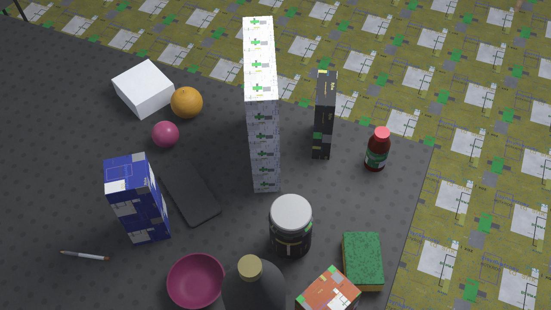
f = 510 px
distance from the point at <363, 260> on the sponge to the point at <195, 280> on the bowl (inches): 12.1
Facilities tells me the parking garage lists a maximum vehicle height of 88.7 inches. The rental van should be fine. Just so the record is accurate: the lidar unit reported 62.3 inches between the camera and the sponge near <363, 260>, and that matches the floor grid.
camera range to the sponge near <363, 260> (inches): 62.3
